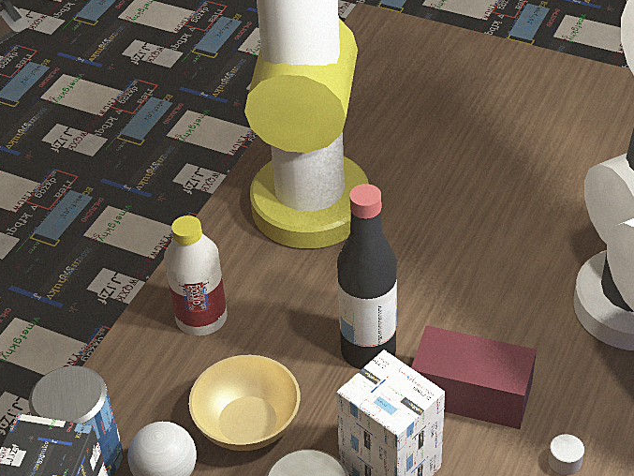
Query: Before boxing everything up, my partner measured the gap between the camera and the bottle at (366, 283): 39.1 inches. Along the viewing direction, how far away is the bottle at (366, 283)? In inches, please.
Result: 39.1
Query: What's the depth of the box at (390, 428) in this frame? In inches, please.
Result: 35.7
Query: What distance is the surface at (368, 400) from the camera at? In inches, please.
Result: 36.5
